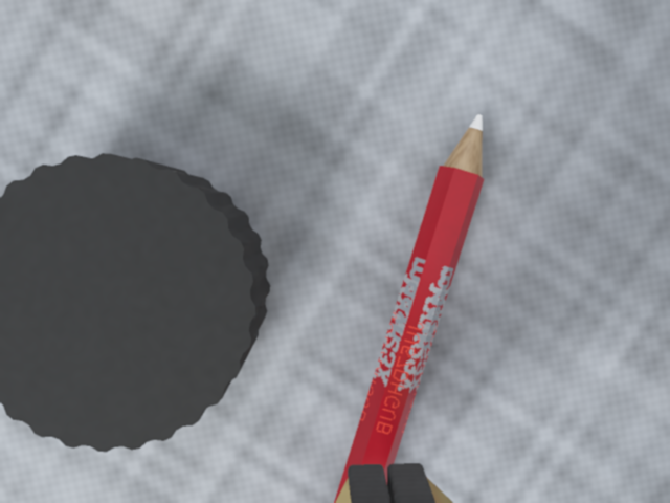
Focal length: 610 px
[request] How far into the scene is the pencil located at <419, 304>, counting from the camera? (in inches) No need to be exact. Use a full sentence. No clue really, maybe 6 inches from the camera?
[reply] The z-distance from the camera to the pencil located at <419, 304> is 5 inches.
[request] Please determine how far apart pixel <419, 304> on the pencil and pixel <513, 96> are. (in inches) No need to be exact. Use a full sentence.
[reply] As the crow flies, pixel <419, 304> on the pencil to pixel <513, 96> is 2 inches.
